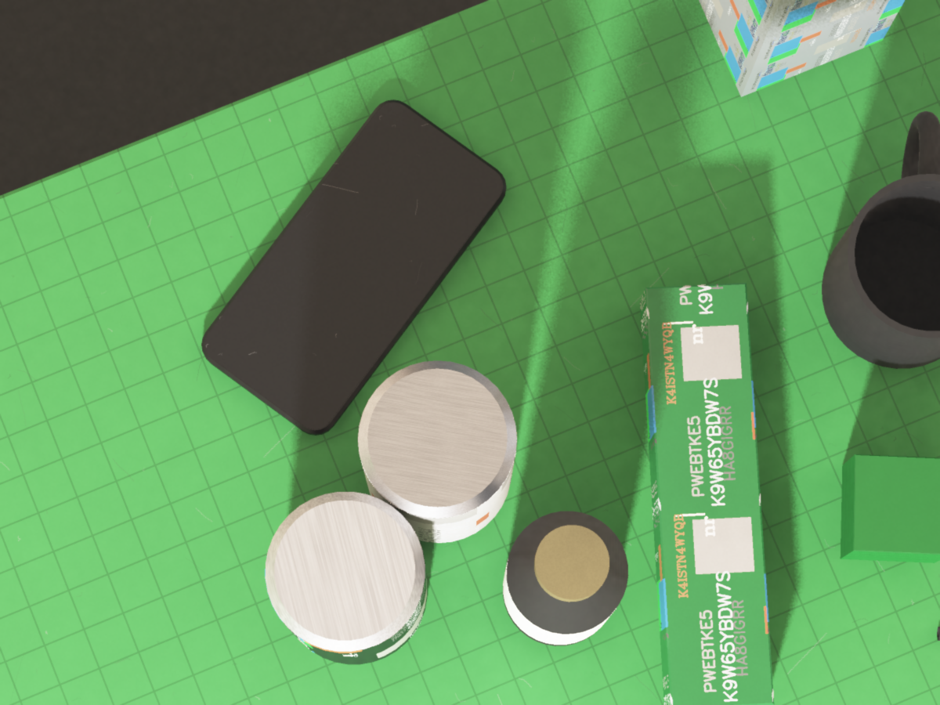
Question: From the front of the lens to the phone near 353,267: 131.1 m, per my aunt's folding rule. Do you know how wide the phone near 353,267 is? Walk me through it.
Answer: 131.1 m can't be right, so I'll go by the picture.
Distance ~ 131.1 cm
Opposite edges: (290, 219), (416, 313)
Apparent span = sqrt((416 - 290)**2 + (313 - 219)**2) = 157 px
Focal length ~ 2860 px
Actual span = distance * apparent span / focal length = 131.1 * 157 / 2860 = 7.2 cm
